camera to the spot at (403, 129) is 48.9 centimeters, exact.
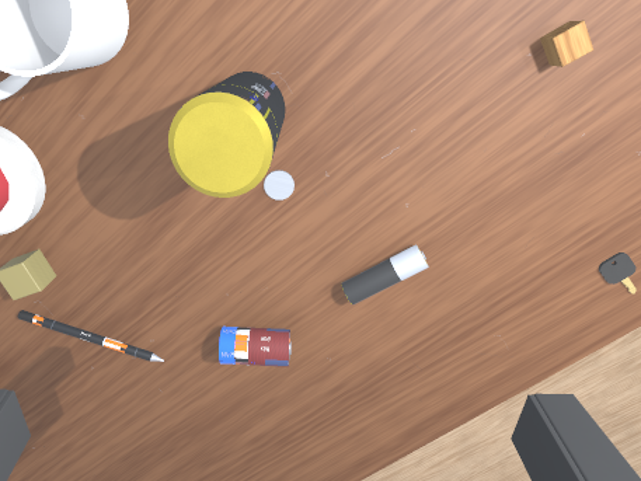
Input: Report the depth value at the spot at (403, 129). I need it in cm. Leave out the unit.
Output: 48.9
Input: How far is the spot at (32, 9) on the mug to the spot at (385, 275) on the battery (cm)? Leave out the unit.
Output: 43.1
